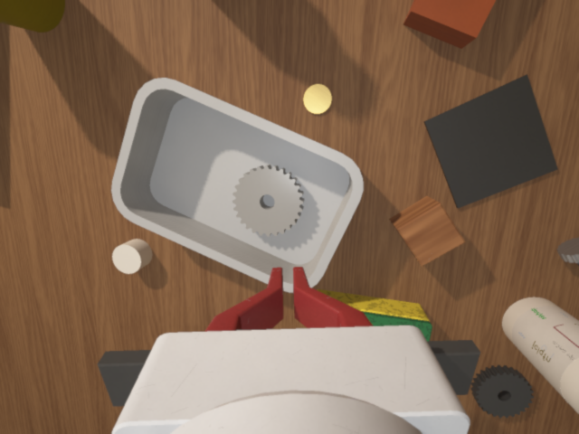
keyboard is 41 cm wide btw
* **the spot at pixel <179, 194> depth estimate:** 27.7 cm
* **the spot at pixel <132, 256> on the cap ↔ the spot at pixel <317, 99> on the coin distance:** 21.1 cm
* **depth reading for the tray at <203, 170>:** 26.9 cm
